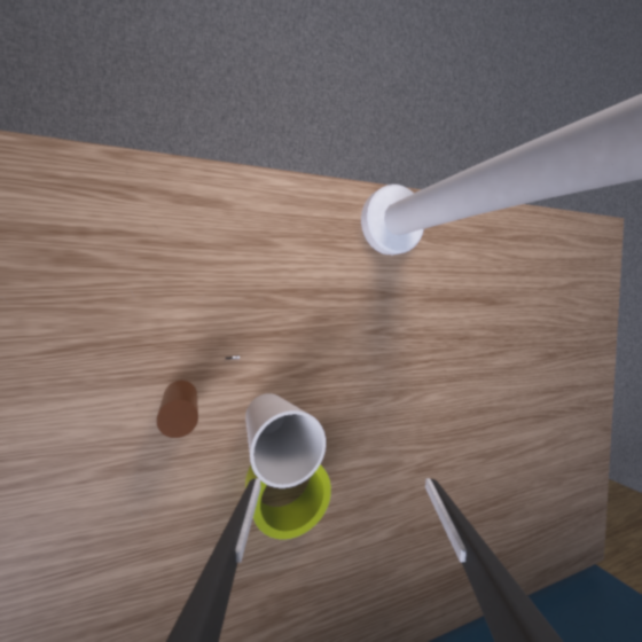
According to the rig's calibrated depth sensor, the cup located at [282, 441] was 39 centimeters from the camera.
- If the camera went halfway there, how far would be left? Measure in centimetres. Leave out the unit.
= 19.5
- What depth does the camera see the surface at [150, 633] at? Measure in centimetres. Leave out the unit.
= 38.1
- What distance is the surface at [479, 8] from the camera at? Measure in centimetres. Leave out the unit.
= 154.7
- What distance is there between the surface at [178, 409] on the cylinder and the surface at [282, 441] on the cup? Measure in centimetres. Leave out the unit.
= 13.6
